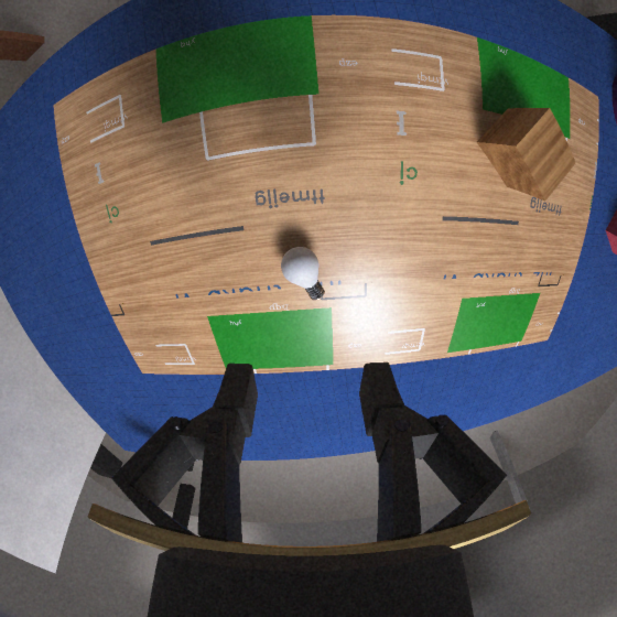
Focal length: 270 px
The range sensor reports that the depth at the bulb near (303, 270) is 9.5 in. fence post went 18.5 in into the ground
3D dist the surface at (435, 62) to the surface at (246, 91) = 7 in
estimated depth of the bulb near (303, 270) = 9.5 in
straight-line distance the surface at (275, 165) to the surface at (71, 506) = 35.1 in
